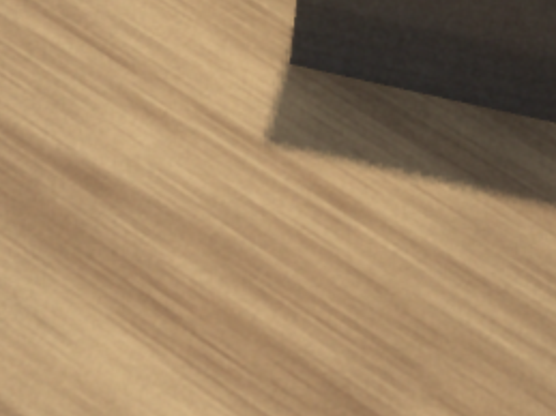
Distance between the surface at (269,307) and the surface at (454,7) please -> ~1.9 in
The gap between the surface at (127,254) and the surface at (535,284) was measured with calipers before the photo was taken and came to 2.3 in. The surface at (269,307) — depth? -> ~7 in
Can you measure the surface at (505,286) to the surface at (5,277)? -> ~2.8 in
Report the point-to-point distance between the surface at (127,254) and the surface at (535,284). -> 2.3 in
